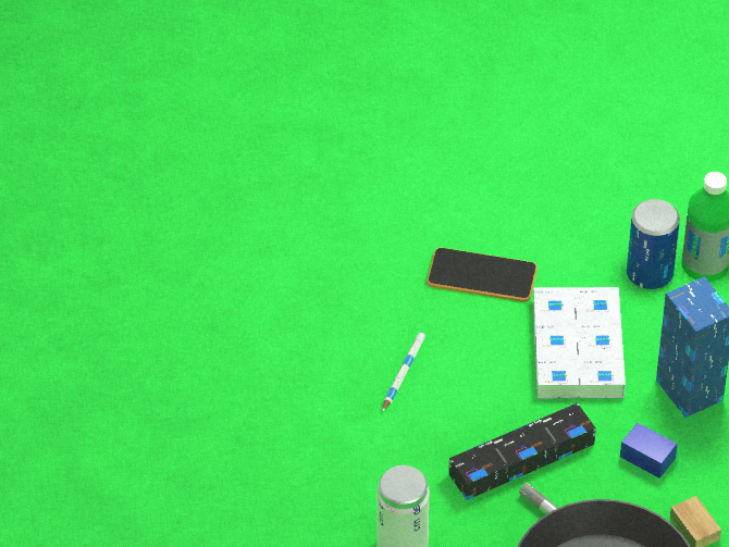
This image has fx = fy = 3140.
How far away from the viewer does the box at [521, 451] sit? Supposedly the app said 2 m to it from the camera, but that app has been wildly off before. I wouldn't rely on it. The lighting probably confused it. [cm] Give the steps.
Physical size ≈ 5.9 cm
Endpoints: (513, 431), (531, 471)
Apparent size = √((531 − 513)² + (471 − 431)²) = 44 px
Depth = focal length × physical size ÷ apparent size = 3140 × 5.9 ÷ 44 = 421.0 cm
